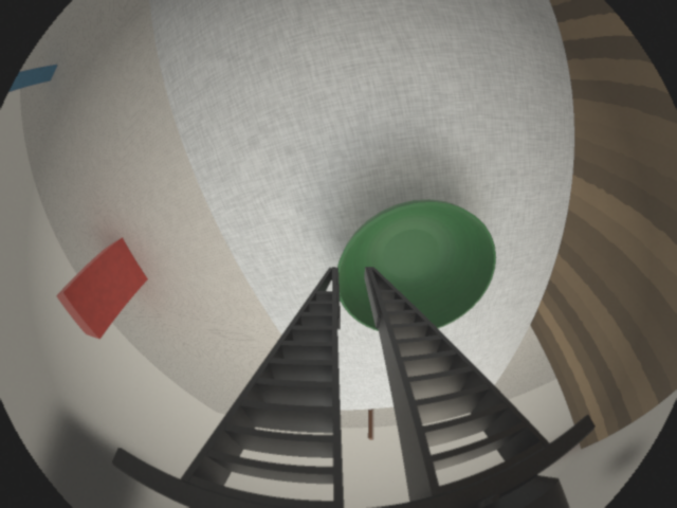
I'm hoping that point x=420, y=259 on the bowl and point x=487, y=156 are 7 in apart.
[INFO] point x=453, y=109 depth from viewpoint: 7 in.
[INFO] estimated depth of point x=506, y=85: 6 in.
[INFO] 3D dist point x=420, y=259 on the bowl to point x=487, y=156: 6 in.
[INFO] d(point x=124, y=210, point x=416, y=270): 82 in.
